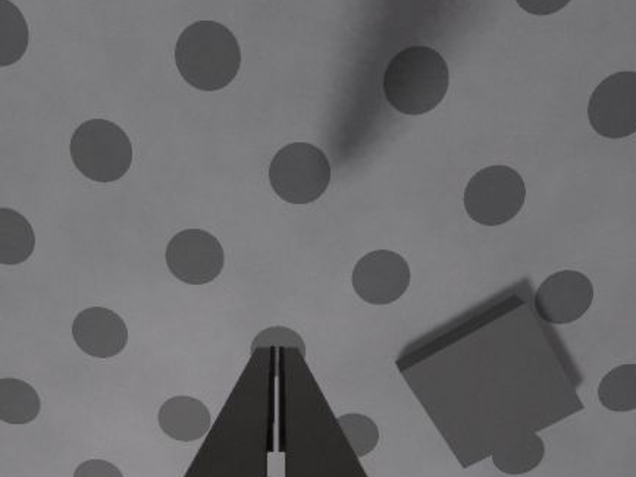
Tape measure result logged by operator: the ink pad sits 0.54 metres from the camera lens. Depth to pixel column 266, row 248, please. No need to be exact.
0.17 metres
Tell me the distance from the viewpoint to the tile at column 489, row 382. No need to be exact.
0.18 metres
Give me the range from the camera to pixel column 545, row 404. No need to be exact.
0.19 metres
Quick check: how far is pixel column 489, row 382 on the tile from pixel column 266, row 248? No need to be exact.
0.11 metres
